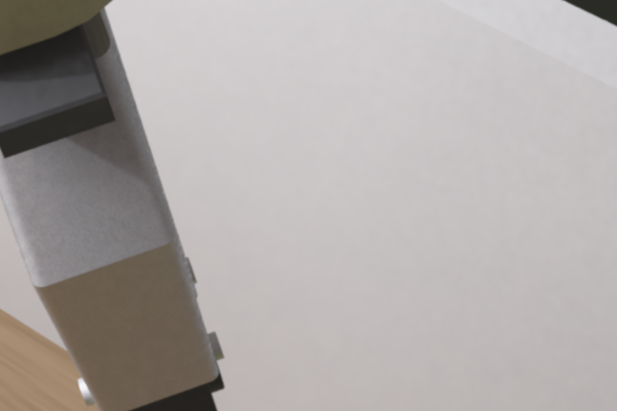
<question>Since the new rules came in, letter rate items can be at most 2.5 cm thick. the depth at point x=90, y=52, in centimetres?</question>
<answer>approx. 22.4 cm</answer>
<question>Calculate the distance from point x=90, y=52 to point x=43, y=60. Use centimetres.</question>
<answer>approx. 0.6 cm</answer>
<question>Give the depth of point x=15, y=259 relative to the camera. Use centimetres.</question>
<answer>approx. 69 cm</answer>
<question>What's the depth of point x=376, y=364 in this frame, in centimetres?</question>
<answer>approx. 58.9 cm</answer>
